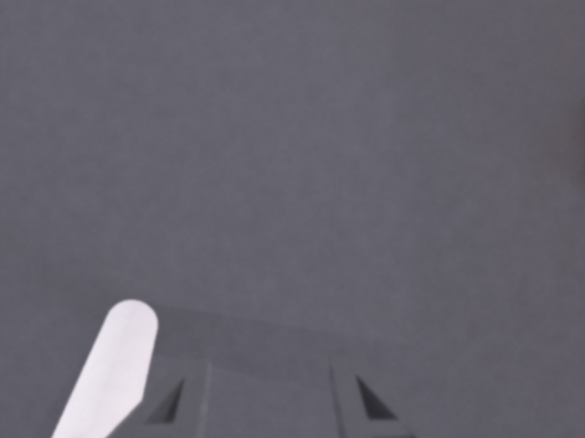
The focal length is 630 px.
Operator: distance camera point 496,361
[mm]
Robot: ~1225 mm.
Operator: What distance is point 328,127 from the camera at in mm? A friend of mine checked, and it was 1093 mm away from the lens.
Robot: 1093 mm.
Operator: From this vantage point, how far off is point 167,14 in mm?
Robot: ~1021 mm.
